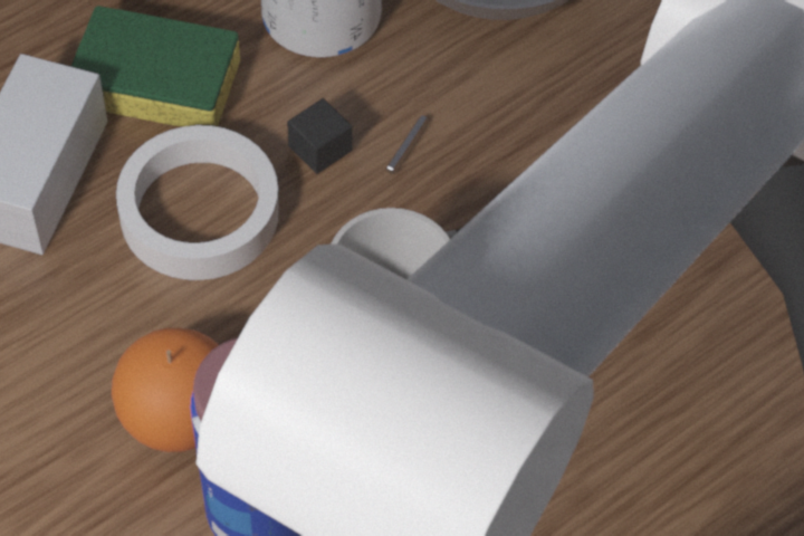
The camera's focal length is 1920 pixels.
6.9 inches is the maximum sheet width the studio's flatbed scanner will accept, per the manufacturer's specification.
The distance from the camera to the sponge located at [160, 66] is 47.5 inches.
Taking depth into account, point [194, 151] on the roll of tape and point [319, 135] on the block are 3.1 inches apart.
